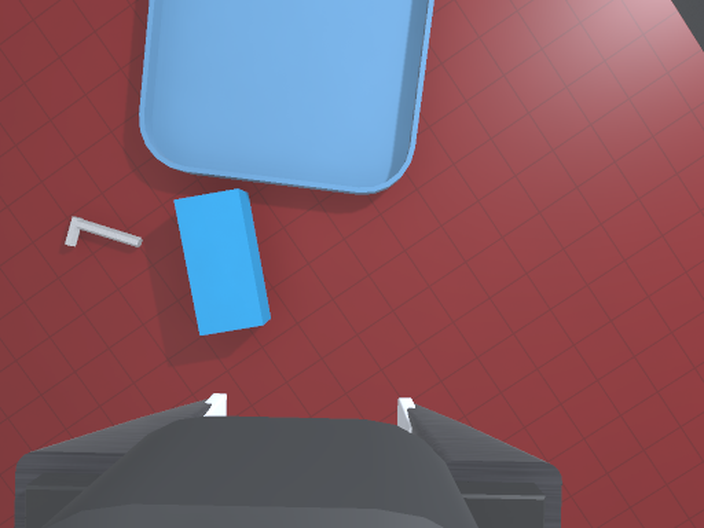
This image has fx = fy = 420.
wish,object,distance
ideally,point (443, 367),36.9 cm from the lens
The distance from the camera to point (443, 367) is 34.4 cm.
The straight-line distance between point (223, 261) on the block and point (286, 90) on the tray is 14.2 cm.
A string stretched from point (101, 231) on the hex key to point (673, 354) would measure 46.6 cm.
